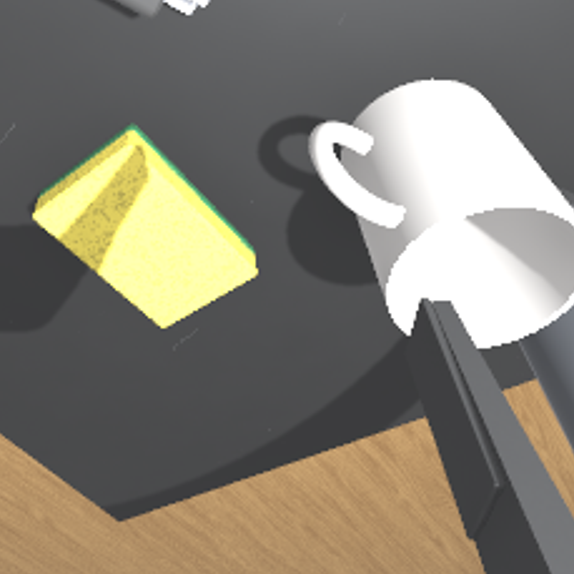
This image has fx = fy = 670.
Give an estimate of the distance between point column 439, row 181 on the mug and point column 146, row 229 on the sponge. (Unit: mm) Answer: 154 millimeters.
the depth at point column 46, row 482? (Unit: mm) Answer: 1902 millimeters.
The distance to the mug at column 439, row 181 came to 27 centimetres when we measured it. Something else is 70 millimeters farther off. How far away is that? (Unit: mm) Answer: 340 millimeters.
